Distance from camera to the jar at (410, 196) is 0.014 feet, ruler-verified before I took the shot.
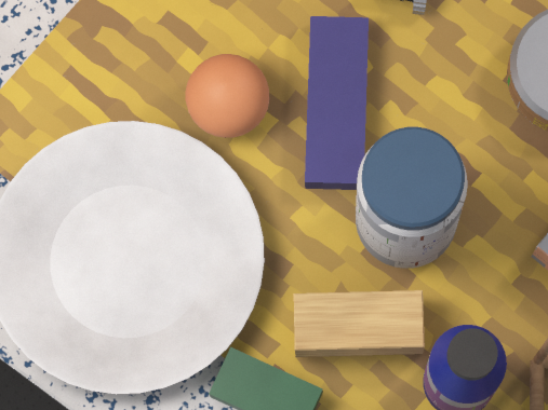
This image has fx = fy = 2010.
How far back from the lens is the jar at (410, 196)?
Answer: That 0.014 feet doesn't fit this picture. I'd estimate 4.1 feet.
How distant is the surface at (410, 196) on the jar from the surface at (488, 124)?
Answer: 0.6 feet.
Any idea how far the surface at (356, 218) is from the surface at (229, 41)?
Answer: 0.5 feet.
